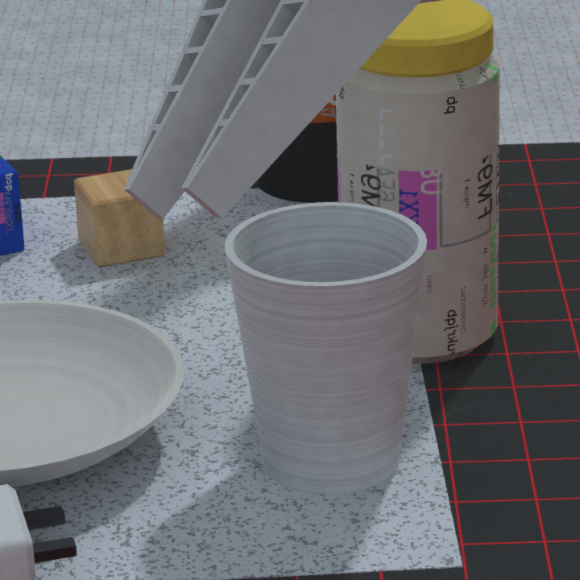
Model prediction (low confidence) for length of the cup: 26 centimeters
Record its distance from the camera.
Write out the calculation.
Physical span: about 10.8 cm
Opposite edges: (325, 202), (325, 494)
Span in the image = 494 - 202 = 292 px
Focal length: about 2380 px
Distance = focal length * physical span / span in the image = 2380 * 10.8 / 292 = 88.0 cm
